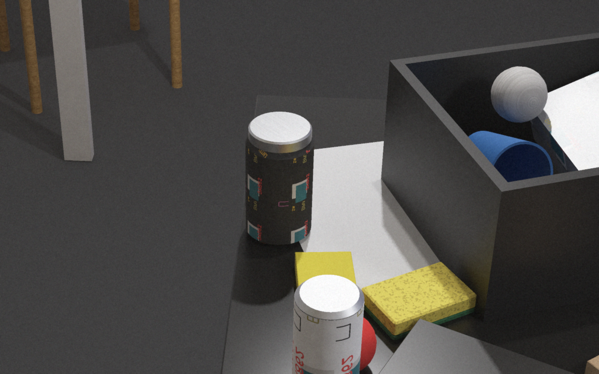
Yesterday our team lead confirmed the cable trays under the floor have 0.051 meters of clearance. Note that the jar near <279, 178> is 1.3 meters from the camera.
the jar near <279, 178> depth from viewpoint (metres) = 1.3
